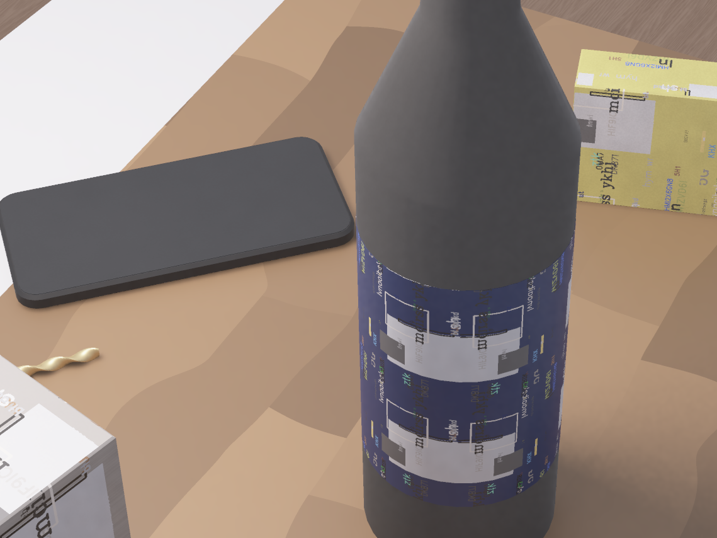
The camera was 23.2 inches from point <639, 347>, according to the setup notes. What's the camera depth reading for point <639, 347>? 23.2 inches
